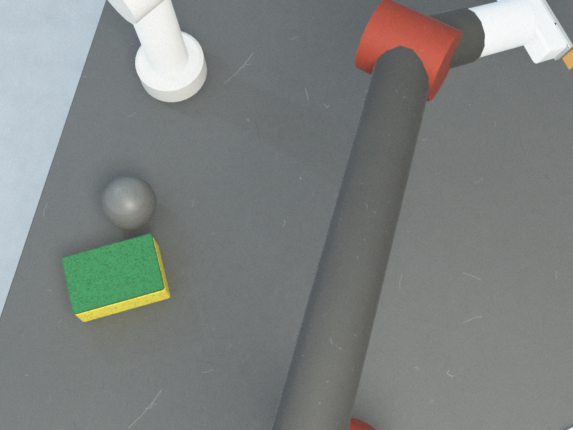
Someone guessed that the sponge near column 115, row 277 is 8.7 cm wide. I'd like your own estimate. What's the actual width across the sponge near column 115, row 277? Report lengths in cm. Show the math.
Distance ≈ 98.3 cm
Endpoints: (106, 245), (124, 310)
Size in pixels = √((124 − 106)² + (310 − 245)²) = 67 px
Focal length ≈ 970 px
Actual size = distance × size in pixels / focal length = 98.3 × 67 / 970 = 6.8 cm
